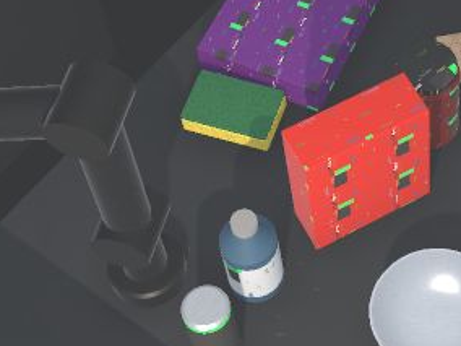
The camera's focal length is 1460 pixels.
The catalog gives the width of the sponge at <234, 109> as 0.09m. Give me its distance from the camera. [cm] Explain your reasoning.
Actual span ≈ 9.0 cm (your figure)
Edges: (225, 138), (241, 80)
Span in pixels = sqrt((241 - 225)^2 + (138 - 80)^2) = 60 px
Distance = focal length * actual span / span in pixels = 1460 * 9.0 / 60 = 219.0 cm
